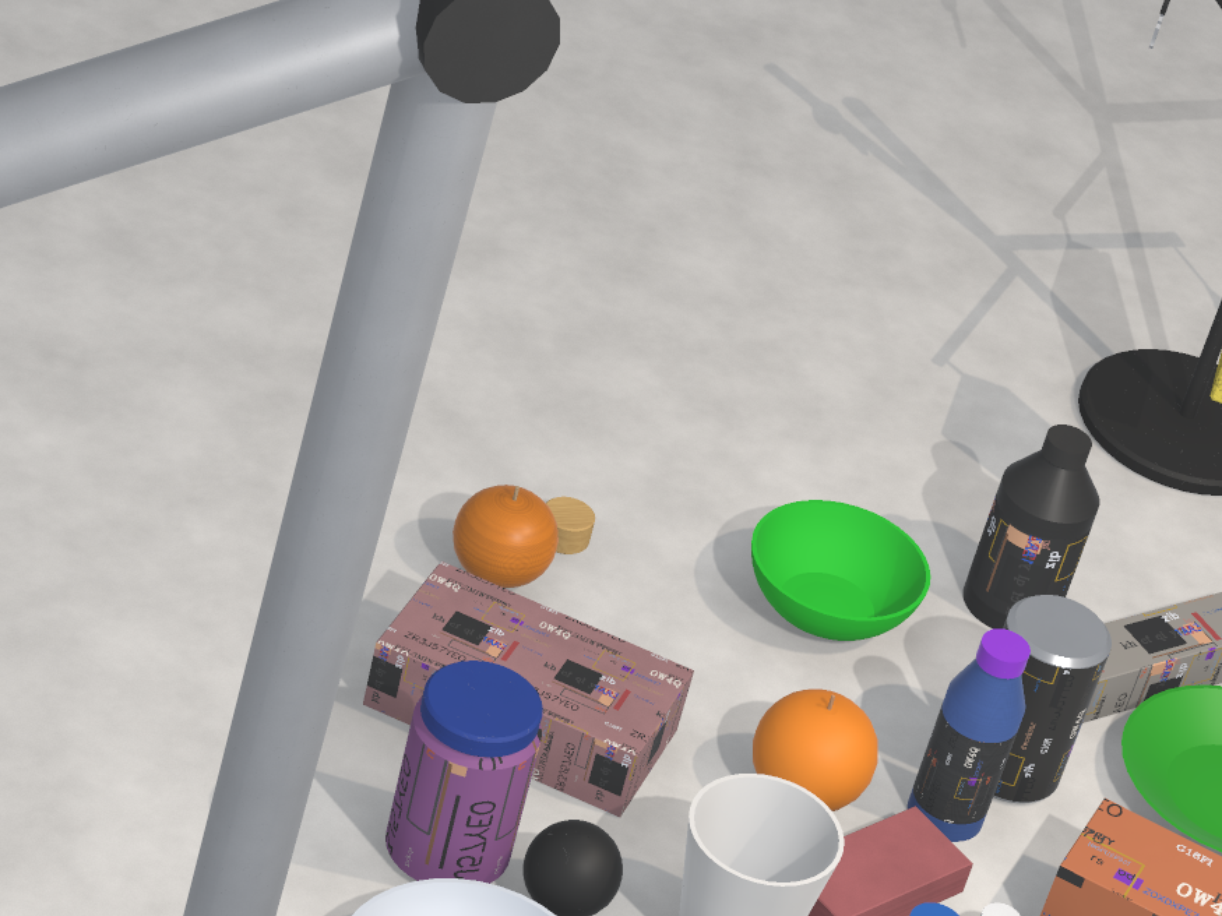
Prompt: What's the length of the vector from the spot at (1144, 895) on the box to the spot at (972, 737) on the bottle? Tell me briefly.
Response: Roughly 0.14 m.

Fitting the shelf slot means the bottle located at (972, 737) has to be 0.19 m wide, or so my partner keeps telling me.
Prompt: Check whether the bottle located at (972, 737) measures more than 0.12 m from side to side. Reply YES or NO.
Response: NO

